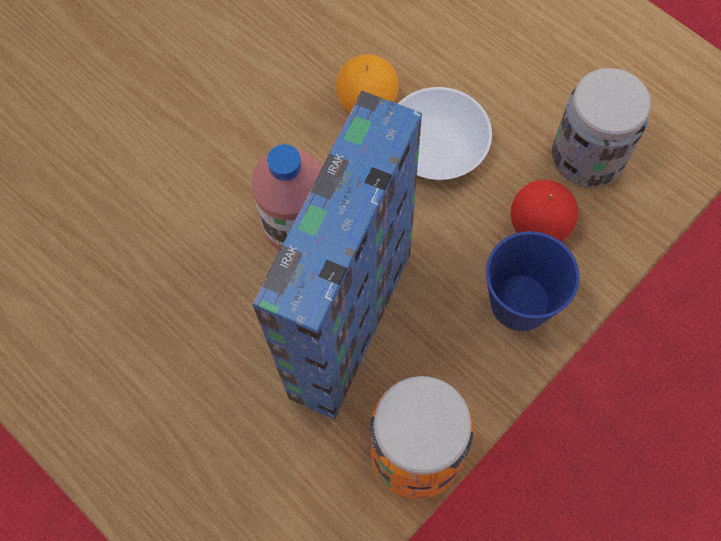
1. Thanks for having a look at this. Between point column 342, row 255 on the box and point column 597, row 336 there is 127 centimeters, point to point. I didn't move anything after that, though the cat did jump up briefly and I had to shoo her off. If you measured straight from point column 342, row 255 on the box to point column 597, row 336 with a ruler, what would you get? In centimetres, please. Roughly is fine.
127 centimeters.
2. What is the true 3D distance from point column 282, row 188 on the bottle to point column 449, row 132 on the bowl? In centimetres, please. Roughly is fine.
Approximately 23 centimeters.
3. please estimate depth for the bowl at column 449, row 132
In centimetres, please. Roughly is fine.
Approximately 99 centimeters.
